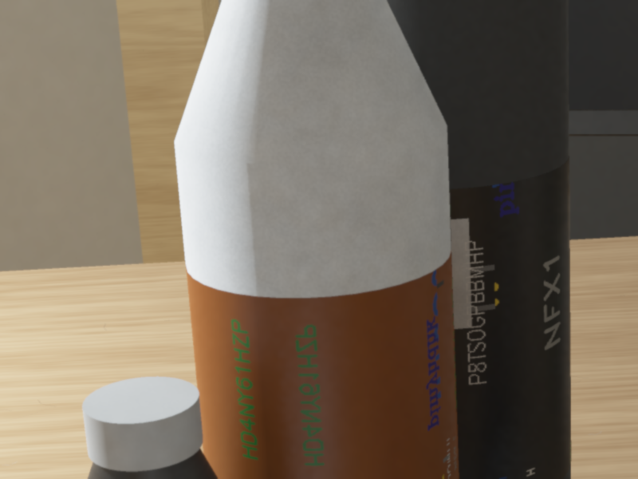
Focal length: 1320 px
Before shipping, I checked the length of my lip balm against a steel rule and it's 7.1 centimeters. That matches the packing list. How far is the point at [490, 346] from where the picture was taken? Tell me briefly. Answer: The z-distance from the camera to the point at [490, 346] is 43.8 centimeters.
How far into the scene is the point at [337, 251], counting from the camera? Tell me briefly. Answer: The distance from the camera to the point at [337, 251] is 34 centimeters.
